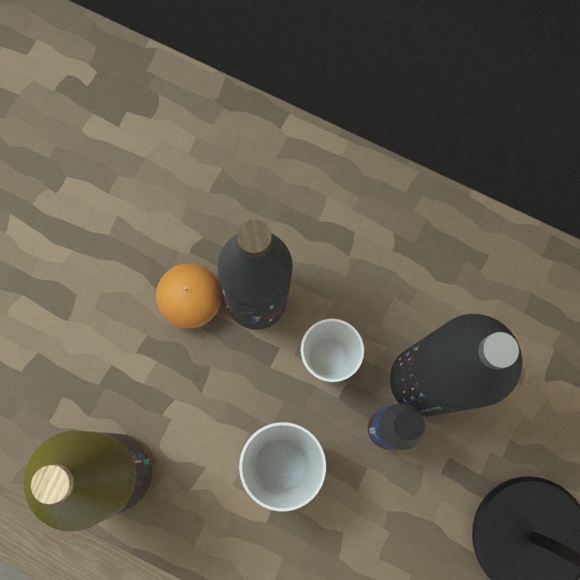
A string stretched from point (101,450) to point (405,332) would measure 428 mm.
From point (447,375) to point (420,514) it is 288 mm.
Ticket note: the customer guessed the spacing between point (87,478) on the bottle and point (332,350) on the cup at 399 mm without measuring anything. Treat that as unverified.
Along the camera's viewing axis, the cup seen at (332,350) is 962 mm out.
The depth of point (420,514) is 932 mm.
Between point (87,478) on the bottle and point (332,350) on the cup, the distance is 384 mm.
